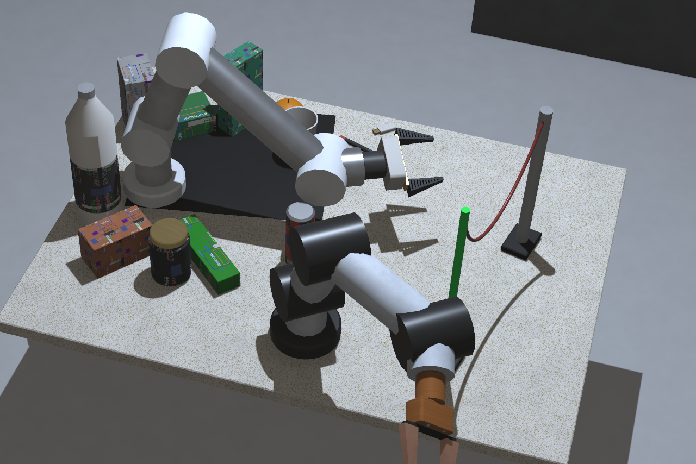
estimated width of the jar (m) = 0.07
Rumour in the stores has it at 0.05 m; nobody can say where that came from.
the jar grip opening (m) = 0.07
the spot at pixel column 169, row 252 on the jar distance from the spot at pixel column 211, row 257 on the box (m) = 0.1
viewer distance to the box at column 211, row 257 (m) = 2.56
